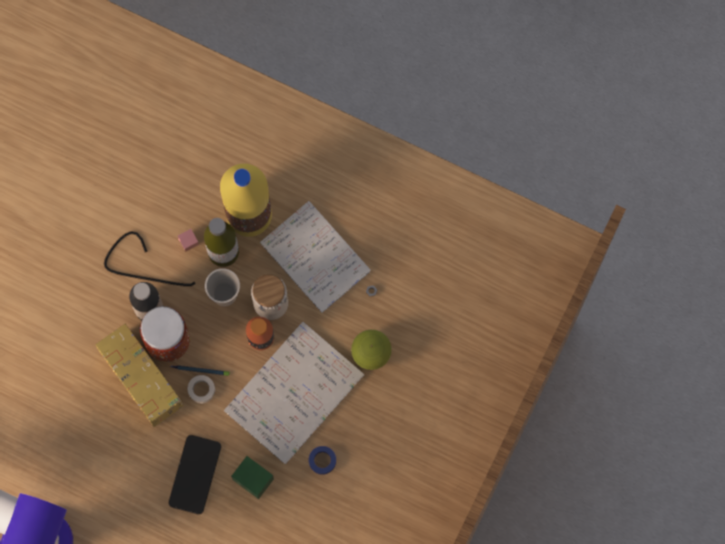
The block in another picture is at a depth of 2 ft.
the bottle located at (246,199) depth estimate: 16 ft.
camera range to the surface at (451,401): 16 ft.
